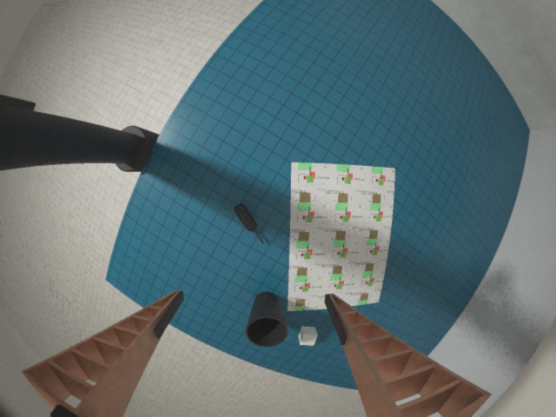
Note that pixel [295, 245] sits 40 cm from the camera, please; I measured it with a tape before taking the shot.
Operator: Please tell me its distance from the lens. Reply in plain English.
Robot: Measured from the camera, pixel [295, 245] is 40 cm away.
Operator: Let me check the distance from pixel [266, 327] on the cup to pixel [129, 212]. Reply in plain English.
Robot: In the real scene, pixel [266, 327] on the cup and pixel [129, 212] are separated by 35.2 cm, point to point.
